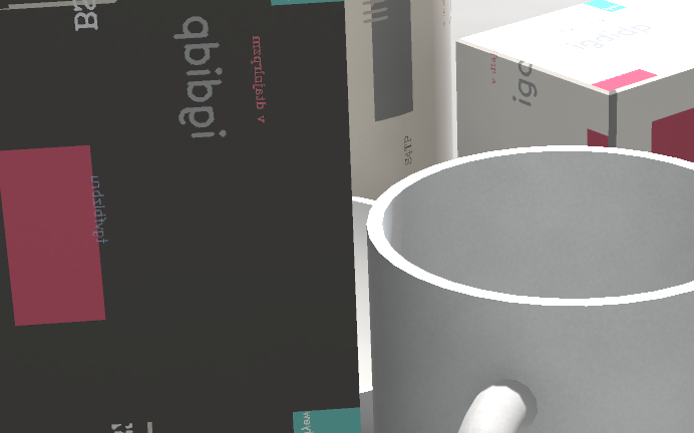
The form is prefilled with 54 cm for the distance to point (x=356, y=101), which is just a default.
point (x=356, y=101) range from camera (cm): 60.4
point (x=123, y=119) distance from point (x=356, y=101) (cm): 36.7
